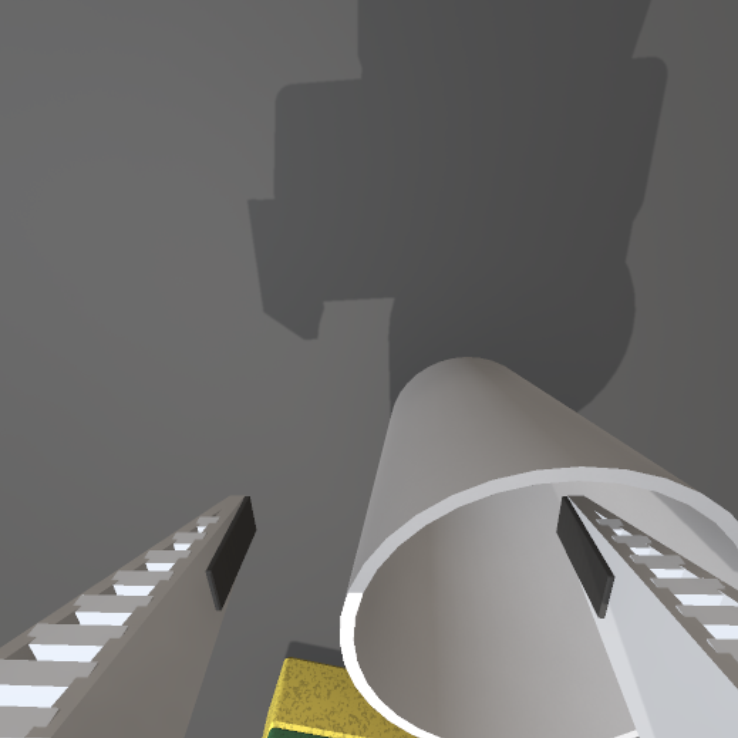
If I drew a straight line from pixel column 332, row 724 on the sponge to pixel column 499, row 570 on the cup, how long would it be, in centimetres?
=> I'd say 14.3 centimeters.
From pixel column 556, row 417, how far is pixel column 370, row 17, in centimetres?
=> Just about 12.9 centimeters.
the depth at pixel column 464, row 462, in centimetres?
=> Looks like 7.9 centimeters.
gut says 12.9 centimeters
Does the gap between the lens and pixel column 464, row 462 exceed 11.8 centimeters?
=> No.
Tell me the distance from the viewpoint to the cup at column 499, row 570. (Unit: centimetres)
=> Close to 14 centimeters.
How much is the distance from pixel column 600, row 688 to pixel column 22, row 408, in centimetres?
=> The distance is about 23.3 centimeters.
